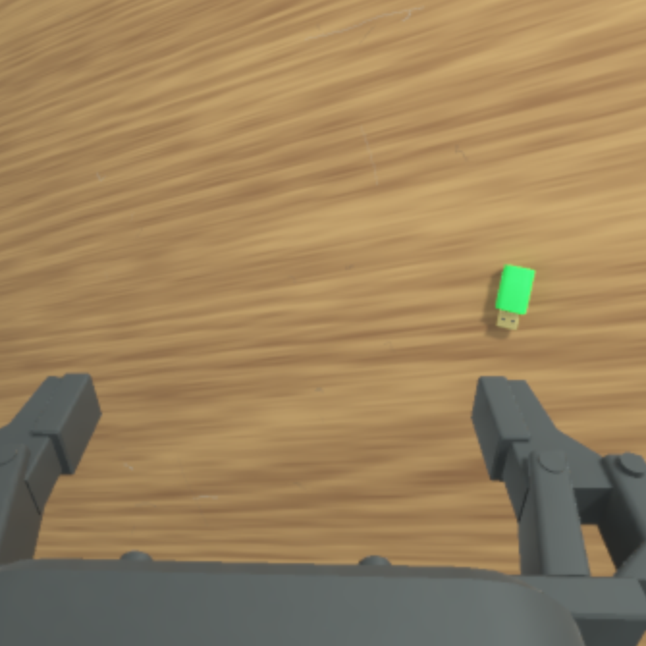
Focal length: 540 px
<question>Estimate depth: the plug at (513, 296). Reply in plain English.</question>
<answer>Depth: 217 mm.</answer>
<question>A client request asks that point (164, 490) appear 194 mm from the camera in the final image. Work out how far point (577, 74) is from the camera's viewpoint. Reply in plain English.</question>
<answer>The camera is 211 mm from point (577, 74).</answer>
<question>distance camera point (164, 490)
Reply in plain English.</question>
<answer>Roughly 286 mm from the viewpoint.</answer>
